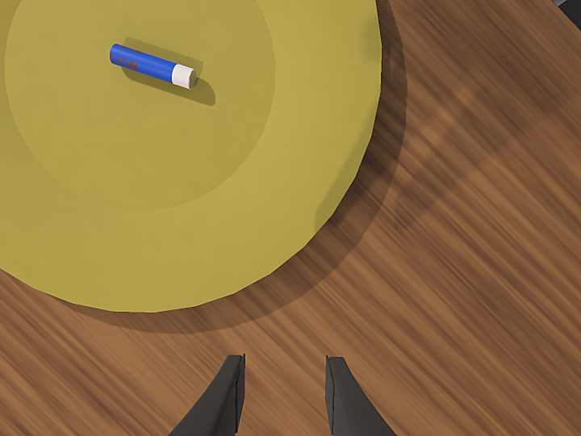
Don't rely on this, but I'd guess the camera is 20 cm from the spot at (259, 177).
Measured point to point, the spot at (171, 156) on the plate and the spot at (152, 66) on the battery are 4.7 cm apart.
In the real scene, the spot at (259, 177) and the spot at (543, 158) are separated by 15.6 cm, point to point.
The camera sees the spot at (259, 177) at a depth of 21 cm.
